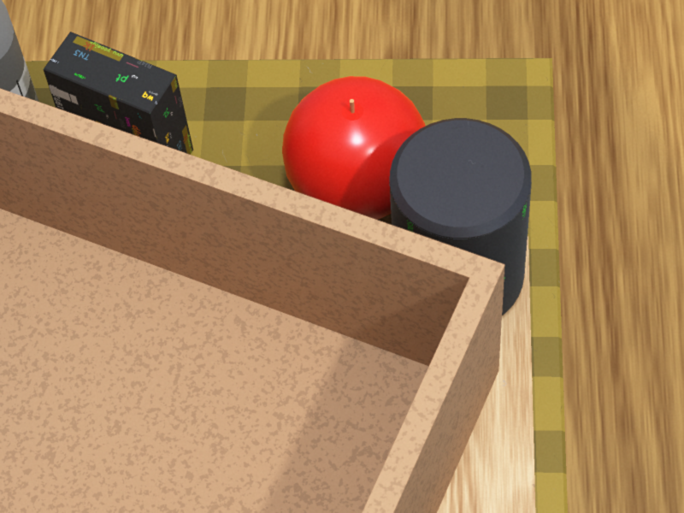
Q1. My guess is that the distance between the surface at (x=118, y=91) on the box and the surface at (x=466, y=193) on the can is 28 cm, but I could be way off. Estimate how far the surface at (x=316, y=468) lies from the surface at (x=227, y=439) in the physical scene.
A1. The distance is about 5.2 cm.

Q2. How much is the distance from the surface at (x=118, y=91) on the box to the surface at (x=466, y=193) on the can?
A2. It comes to 21.6 cm.

